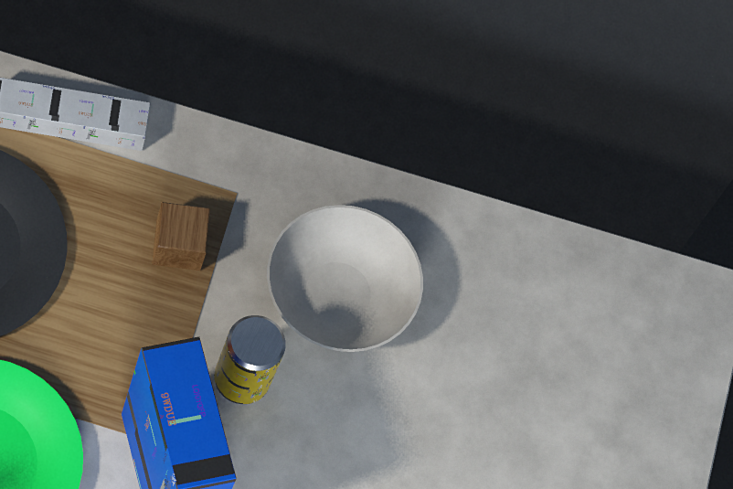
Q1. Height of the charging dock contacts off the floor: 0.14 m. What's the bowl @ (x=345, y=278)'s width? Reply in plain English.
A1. The width across the bowl @ (x=345, y=278) works out to 0.18 m.

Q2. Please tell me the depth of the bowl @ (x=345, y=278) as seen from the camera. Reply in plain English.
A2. The distance between the lens and the bowl @ (x=345, y=278) is 3.34 m.

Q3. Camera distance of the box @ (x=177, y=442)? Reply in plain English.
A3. The distance between the lens and the box @ (x=177, y=442) is 3.02 m.

